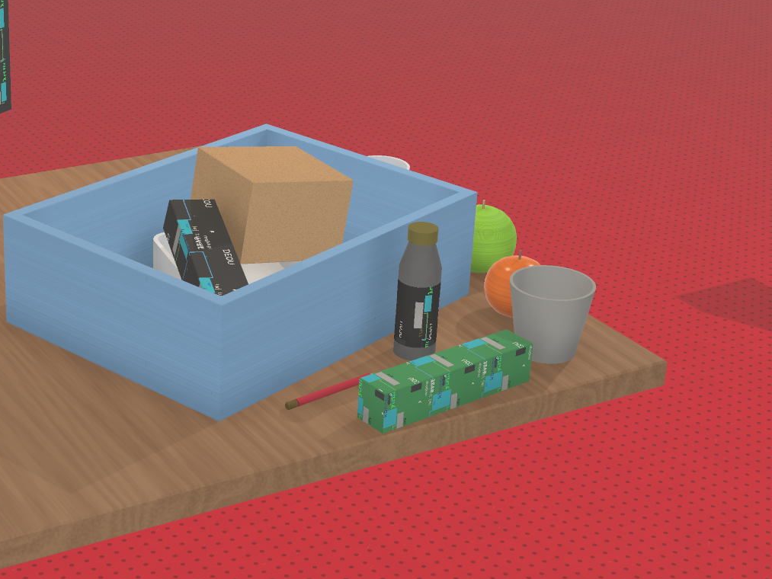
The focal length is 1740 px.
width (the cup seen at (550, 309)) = 0.07 meters
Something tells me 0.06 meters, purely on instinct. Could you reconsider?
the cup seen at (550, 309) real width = 0.07 meters
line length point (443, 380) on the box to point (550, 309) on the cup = 0.15 meters
